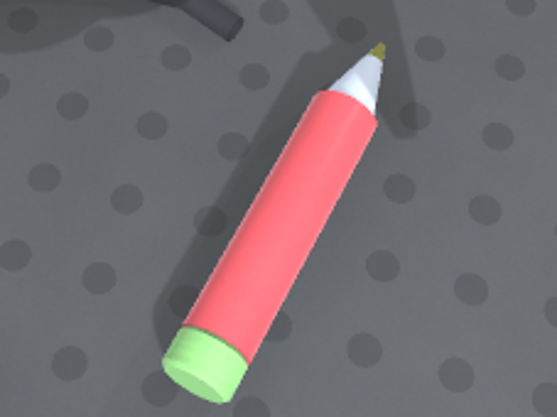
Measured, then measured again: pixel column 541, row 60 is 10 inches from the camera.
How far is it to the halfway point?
5 inches
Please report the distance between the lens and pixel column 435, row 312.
~8.9 inches
